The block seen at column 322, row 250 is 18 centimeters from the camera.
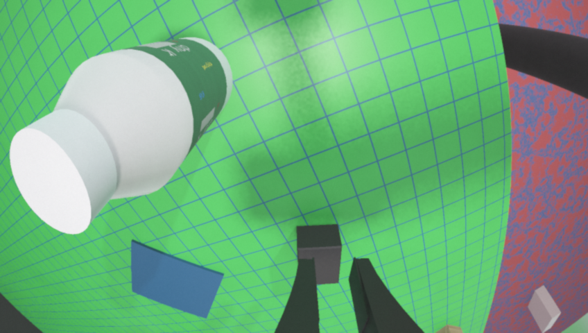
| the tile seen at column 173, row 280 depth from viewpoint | 23.3 centimeters |
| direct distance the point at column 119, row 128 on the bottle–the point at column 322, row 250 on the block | 15 centimeters |
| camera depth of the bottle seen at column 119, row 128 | 6.3 centimeters |
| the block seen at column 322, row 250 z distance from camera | 18 centimeters |
